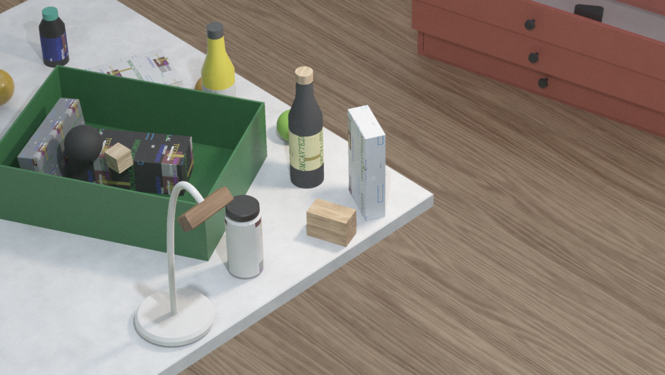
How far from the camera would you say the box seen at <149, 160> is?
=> Its depth is about 3.2 m.
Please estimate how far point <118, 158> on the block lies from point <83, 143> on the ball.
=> Close to 0.07 m.
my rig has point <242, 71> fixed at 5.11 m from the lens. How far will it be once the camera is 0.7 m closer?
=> That would be 4.41 m.
